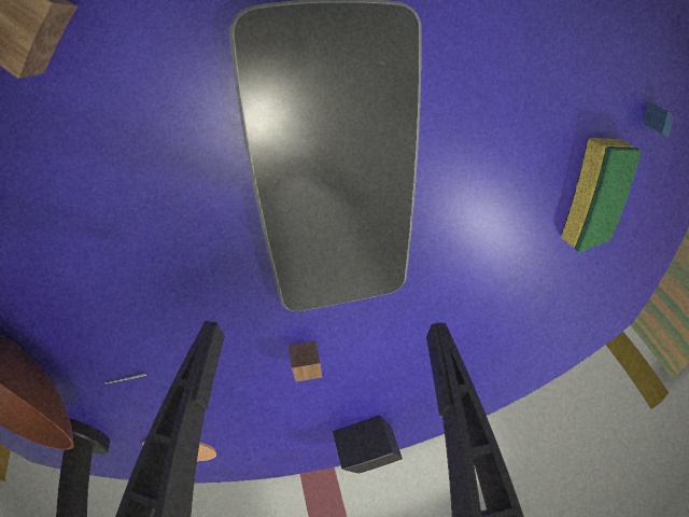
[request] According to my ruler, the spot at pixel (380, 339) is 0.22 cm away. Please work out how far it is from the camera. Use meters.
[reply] 0.22 cm can't be right. It looks like about 0.224 m.
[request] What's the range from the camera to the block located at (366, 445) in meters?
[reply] 0.302 m.
